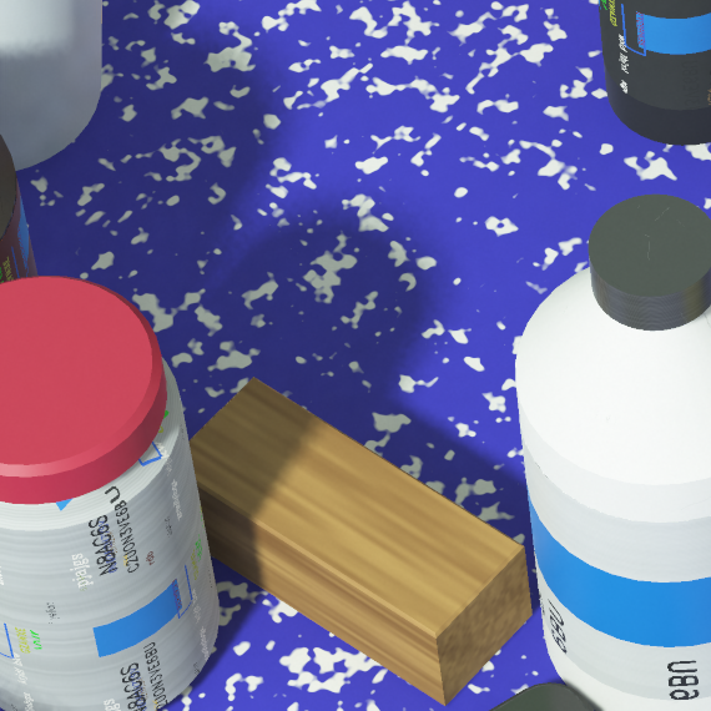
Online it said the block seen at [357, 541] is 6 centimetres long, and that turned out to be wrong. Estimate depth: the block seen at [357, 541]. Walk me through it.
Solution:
True size ≈ 9.4 cm
Edges: (192, 437), (506, 640)
Size in pixels = √((506 - 192)² + (640 - 437)²) = 374 px
Focal length ≈ 5870 px
Distance = focal length × true size / size in pixels = 5870 × 9.4 / 374 = 147.5 cm
